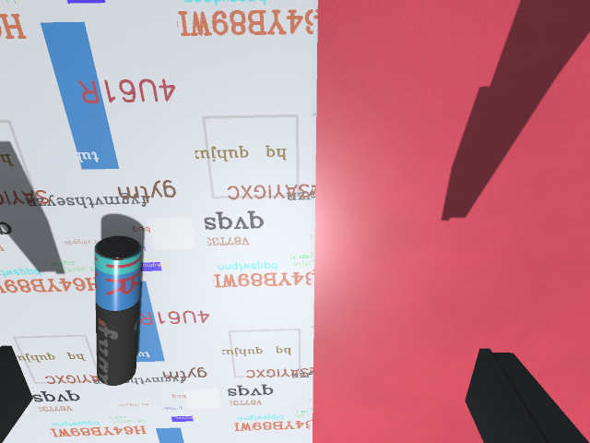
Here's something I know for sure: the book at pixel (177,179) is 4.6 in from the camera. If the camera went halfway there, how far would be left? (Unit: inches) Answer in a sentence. Going by the figure you gave, it's 2.3 in.
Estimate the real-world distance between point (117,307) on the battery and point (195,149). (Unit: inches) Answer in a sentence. Measured point to point, point (117,307) on the battery and point (195,149) are 2.2 in apart.
